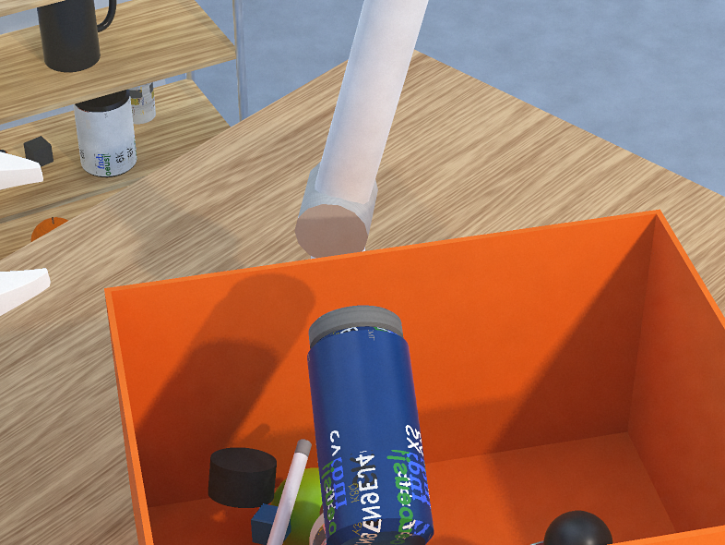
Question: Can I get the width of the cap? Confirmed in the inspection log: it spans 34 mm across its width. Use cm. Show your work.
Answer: True span ≈ 3.4 cm (from the question)
There's nothing to calculate: the width is 3.4 cm.
